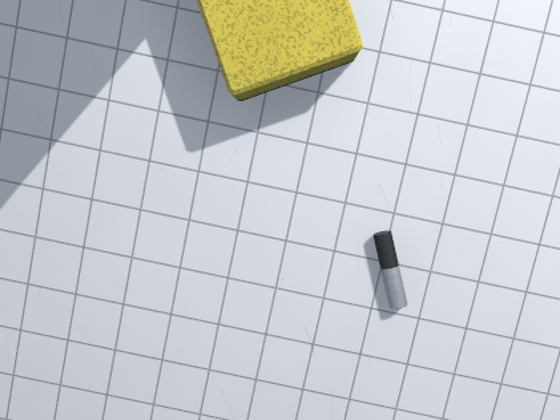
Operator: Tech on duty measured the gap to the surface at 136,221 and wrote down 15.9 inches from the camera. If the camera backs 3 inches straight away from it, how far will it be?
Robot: 18.9 inches
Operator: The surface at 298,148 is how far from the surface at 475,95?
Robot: around 4.8 inches
